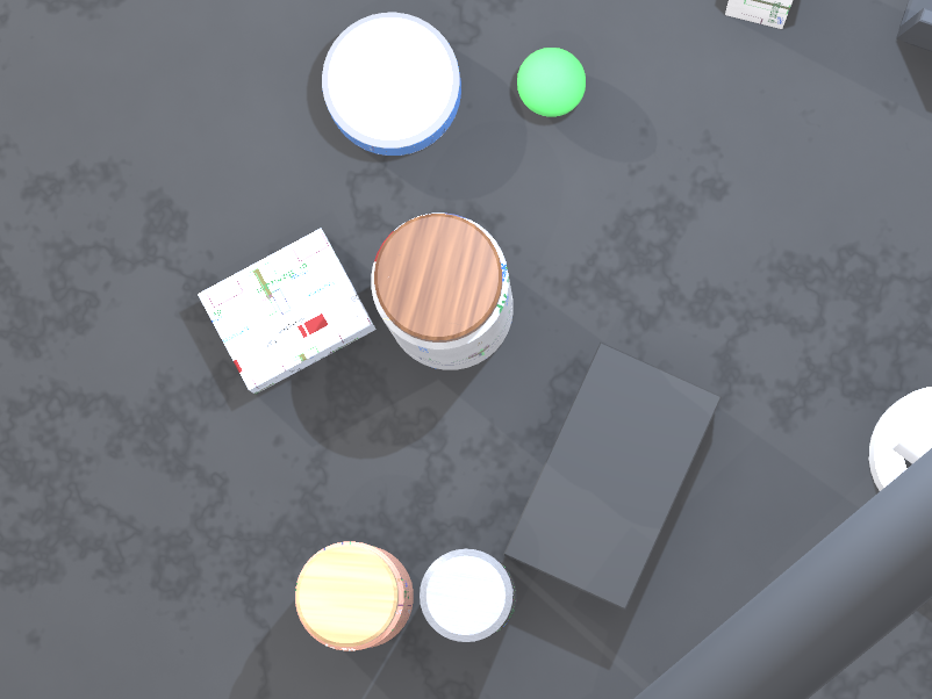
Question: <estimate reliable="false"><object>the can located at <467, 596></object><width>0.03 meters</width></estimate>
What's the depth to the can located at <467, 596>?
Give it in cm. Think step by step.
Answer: Physical size ≈ 5.5 cm
Opposite edges: (420, 595), (516, 595)
Apparent size = 516 - 420 = 96 px
Focal length ≈ 2530 px
Distance = focal length * physical size / apparent size = 2530 * 5.5 / 96 = 144.9 cm
